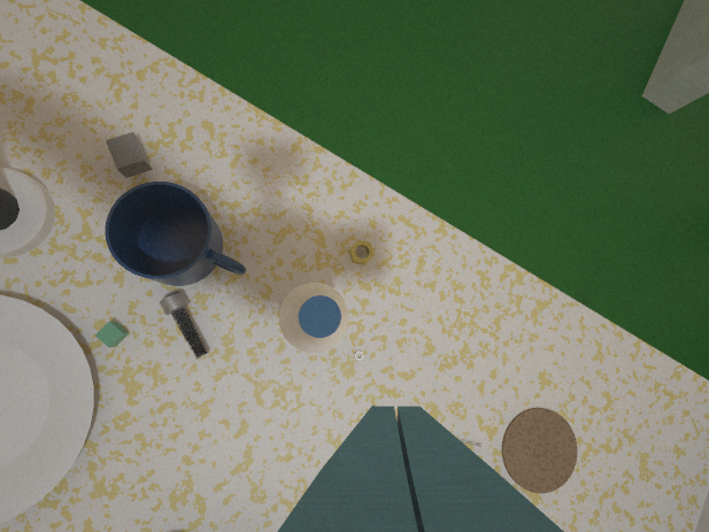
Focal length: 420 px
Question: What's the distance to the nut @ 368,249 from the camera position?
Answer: 19.4 in

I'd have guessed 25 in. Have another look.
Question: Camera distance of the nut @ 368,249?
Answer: 19.4 in

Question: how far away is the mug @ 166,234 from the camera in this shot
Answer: 18.2 in

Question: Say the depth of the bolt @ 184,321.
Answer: 17.4 in

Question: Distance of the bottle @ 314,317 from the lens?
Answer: 11.8 in

